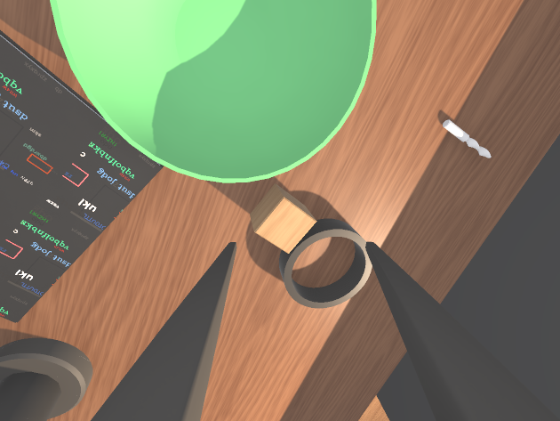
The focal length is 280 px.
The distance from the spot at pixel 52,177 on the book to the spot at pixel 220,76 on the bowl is 144 mm.
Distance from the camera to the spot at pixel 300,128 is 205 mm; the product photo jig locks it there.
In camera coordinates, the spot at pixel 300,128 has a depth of 205 mm.
